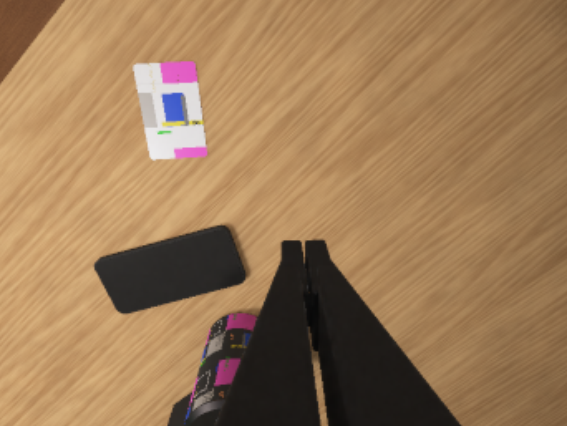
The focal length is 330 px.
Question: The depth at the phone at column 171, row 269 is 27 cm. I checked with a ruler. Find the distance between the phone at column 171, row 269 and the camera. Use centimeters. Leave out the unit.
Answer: 27

